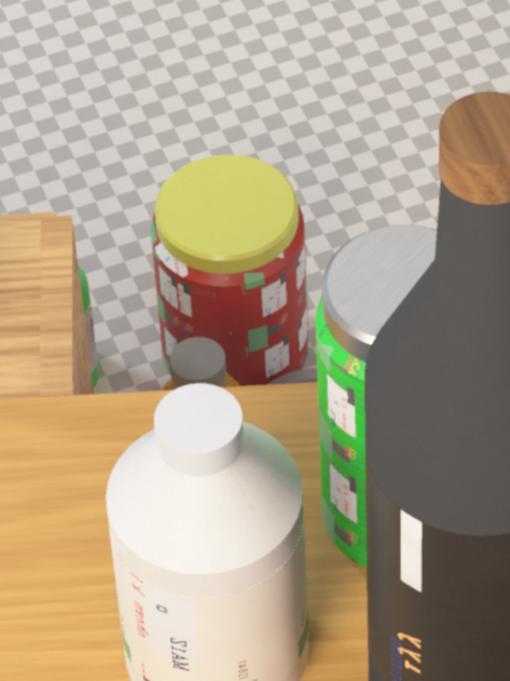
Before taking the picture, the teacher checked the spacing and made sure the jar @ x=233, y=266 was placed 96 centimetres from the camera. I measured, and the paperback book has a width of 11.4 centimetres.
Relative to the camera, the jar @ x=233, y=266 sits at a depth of 96 centimetres.
